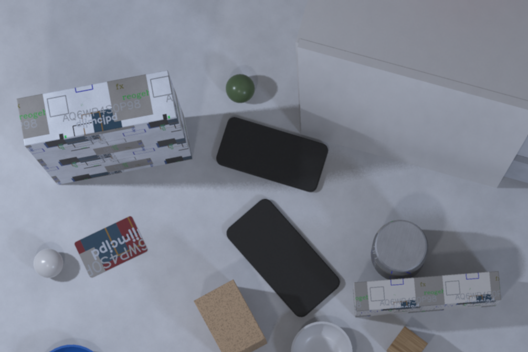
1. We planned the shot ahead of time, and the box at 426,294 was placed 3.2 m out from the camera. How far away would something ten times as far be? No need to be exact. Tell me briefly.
It works out to 32 m.
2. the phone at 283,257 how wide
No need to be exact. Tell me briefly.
0.1 m
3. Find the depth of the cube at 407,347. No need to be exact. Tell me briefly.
The camera is 3.3 m from the cube at 407,347.
